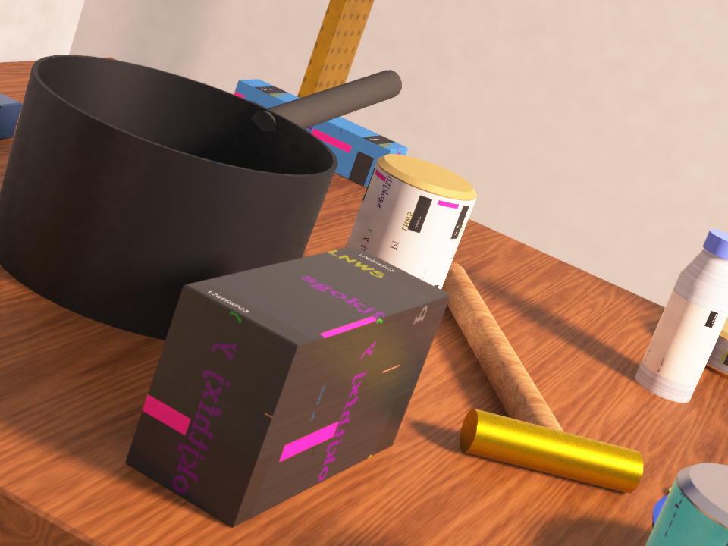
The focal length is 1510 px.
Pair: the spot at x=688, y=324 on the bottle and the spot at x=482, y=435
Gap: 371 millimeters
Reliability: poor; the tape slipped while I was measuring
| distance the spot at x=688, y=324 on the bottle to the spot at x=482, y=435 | 288 millimeters. |
